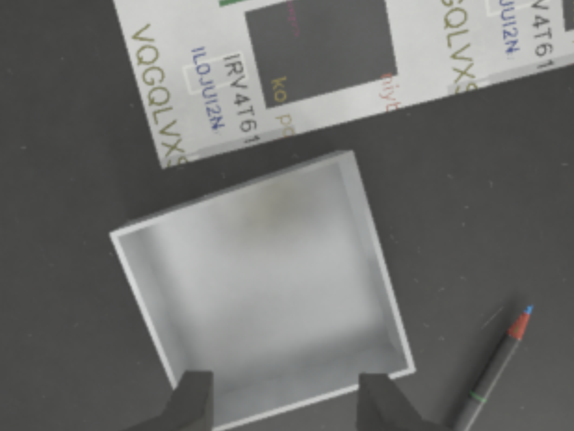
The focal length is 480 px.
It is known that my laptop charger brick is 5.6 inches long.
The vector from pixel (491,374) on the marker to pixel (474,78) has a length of 7.4 inches.
